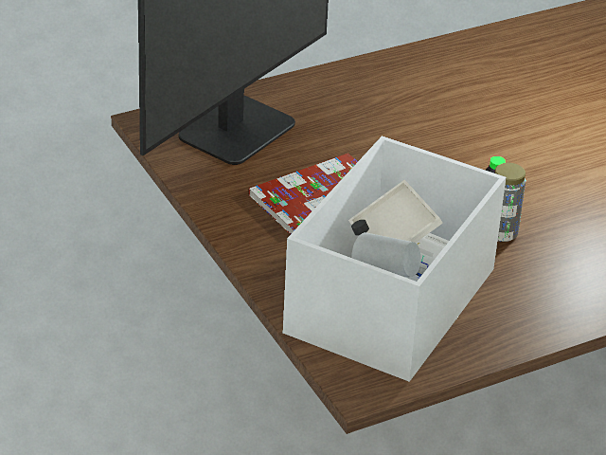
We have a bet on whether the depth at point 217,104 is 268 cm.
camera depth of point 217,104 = 374 cm
